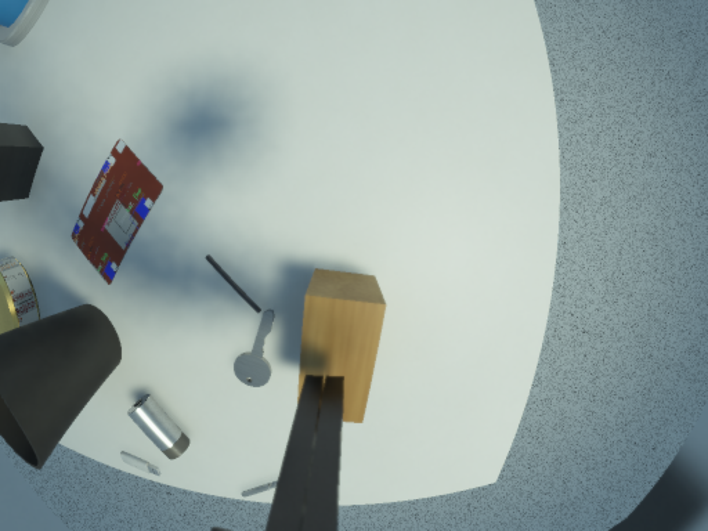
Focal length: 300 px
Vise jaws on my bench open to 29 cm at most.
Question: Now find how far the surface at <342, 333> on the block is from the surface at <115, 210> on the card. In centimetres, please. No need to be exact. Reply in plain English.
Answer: Between the surface at <115, 210> on the card and the surface at <342, 333> on the block, the distance is 16 cm.

